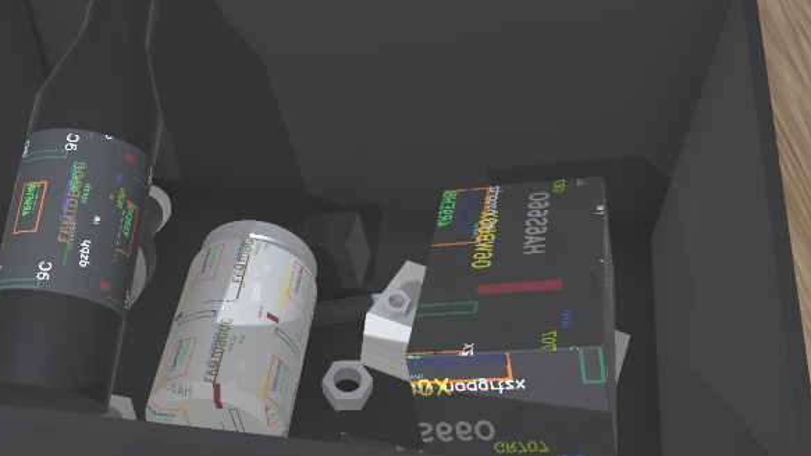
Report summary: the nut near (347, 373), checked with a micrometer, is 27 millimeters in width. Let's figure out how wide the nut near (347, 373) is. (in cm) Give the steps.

True span ≈ 2.7 cm (as stated)
Answer: 2.7 cm
